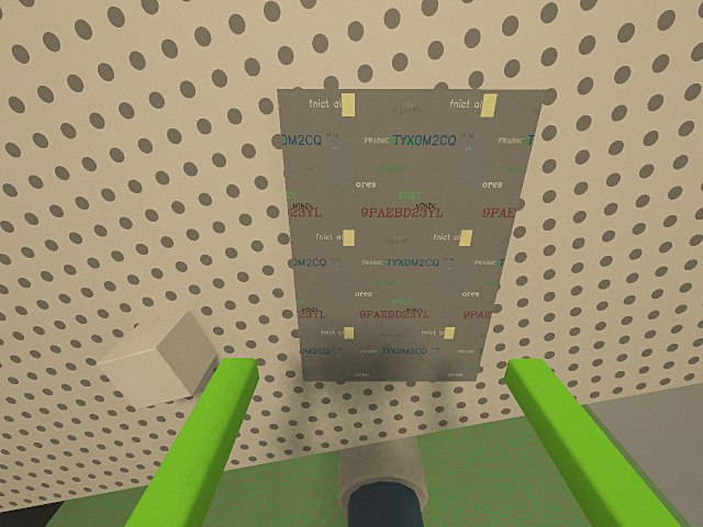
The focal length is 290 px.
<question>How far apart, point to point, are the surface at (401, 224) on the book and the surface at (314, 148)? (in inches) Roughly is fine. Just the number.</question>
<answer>3</answer>
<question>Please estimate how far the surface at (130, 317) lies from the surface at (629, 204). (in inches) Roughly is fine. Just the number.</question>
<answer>14</answer>
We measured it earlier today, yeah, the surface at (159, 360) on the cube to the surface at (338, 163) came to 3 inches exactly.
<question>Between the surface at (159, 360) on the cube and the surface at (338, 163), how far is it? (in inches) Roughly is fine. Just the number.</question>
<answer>3</answer>
